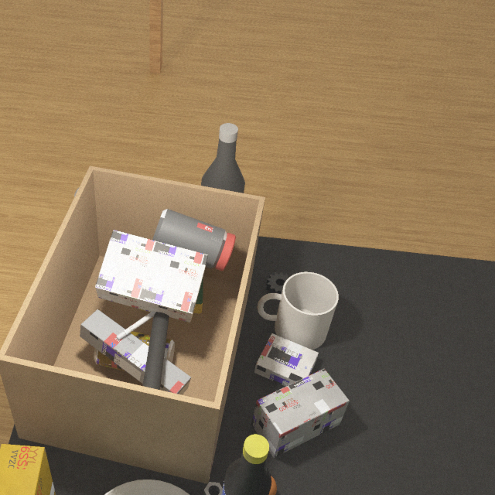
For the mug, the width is 10.7 cm.
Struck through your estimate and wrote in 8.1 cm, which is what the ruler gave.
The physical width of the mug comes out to 8.1 cm.
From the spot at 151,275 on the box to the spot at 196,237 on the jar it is 7.5 cm.
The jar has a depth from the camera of 84.5 cm.
